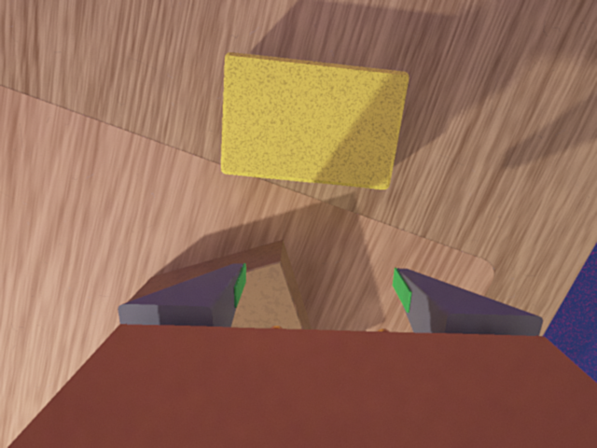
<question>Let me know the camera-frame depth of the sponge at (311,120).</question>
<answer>17.3 cm</answer>
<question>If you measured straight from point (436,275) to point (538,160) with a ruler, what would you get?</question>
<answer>9.9 cm</answer>
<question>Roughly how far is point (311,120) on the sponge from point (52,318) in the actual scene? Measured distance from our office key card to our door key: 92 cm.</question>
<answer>23.3 cm</answer>
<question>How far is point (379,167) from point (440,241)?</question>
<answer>8.4 cm</answer>
